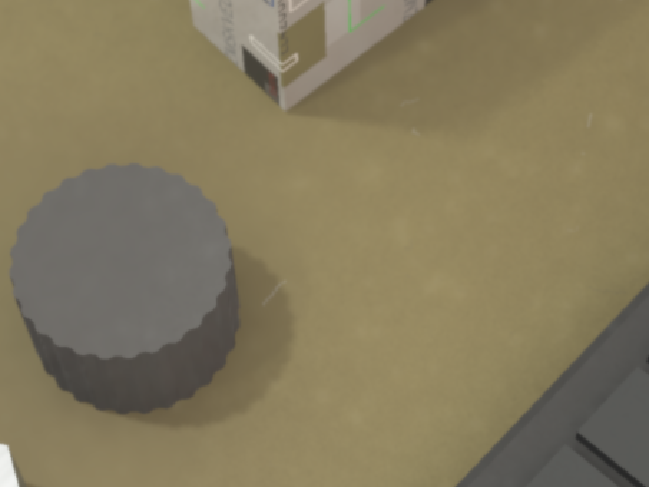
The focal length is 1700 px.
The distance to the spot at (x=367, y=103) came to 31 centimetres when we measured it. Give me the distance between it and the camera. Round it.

31 centimetres, as you mentioned.

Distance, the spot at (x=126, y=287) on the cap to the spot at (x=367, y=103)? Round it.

7 centimetres

